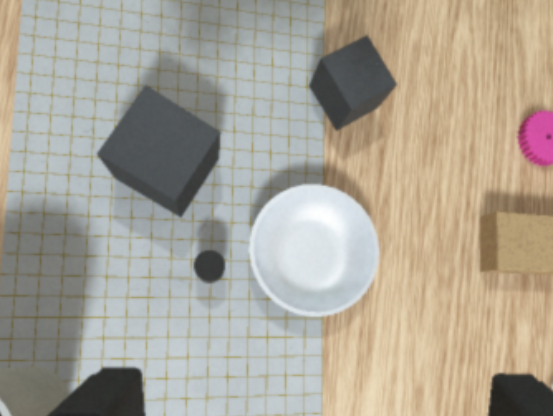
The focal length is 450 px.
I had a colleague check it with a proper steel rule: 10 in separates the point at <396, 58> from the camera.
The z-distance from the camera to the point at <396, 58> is 10 in.
